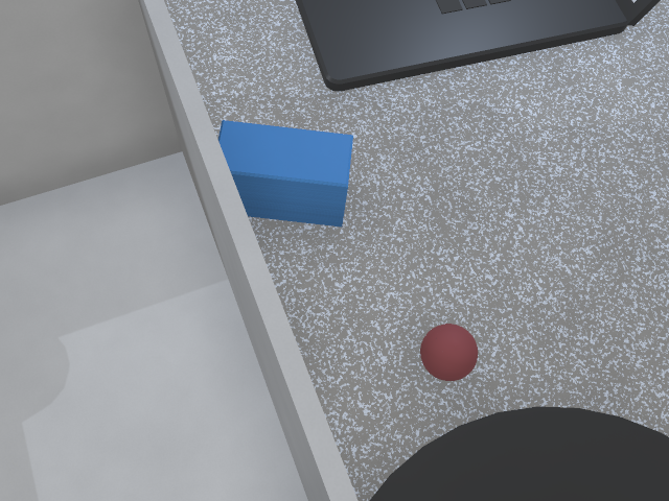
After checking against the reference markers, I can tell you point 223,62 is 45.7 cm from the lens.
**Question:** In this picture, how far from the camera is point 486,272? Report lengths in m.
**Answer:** around 0.403 m

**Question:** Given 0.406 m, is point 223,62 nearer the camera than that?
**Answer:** no

